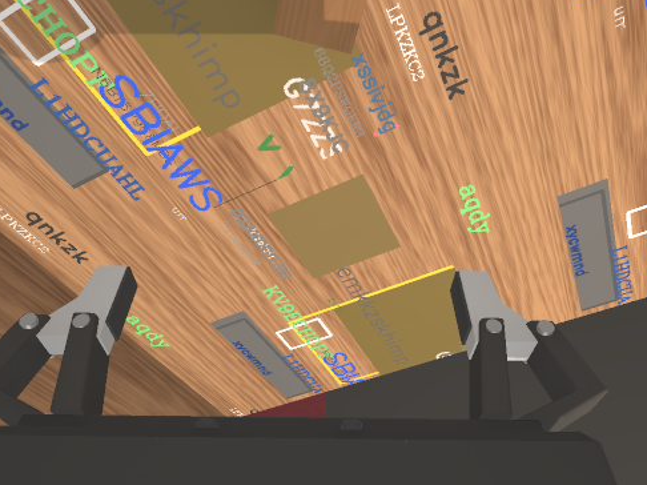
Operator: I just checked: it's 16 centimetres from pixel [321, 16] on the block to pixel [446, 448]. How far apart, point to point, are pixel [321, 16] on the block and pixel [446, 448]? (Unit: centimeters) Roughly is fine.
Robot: 16 centimetres
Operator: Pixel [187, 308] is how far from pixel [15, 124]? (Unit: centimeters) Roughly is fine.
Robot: 16 centimetres
